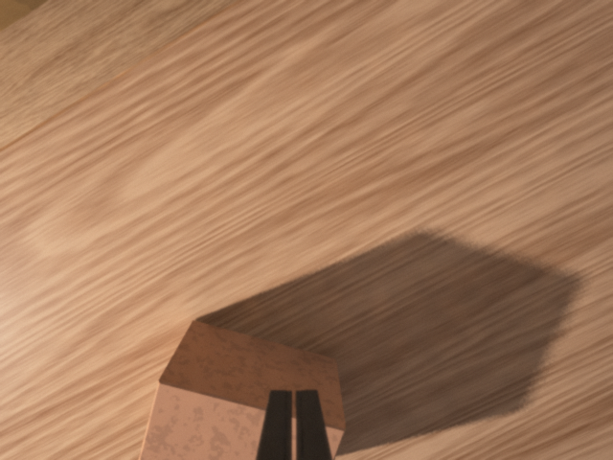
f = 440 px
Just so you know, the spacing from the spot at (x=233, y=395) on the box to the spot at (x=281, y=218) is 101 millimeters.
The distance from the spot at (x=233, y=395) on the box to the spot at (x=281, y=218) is 101 millimeters.
